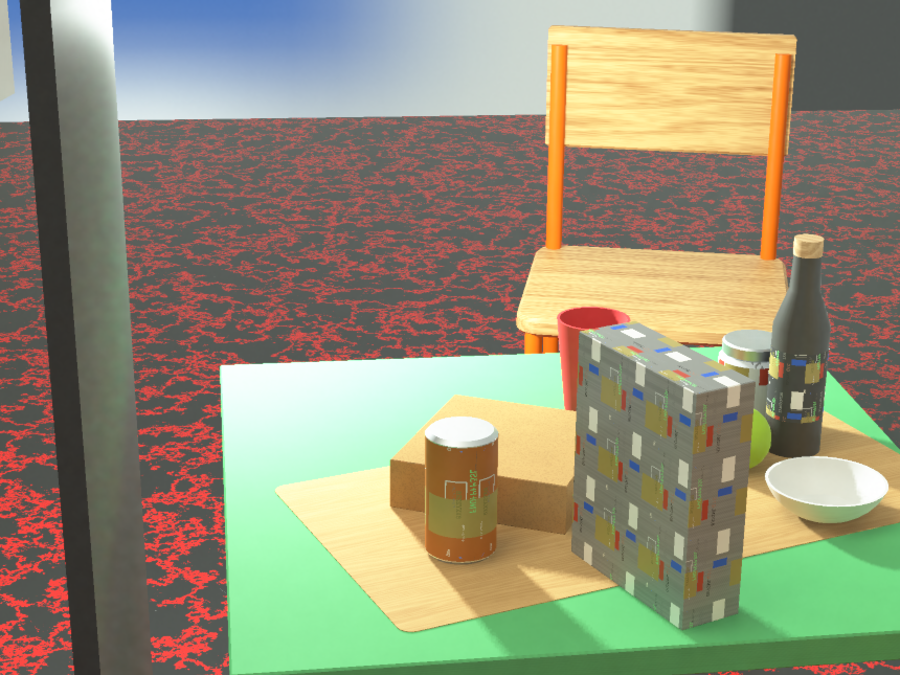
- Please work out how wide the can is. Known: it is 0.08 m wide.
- 0.08 m
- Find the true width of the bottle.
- 0.07 m
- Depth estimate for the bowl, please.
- 2.22 m
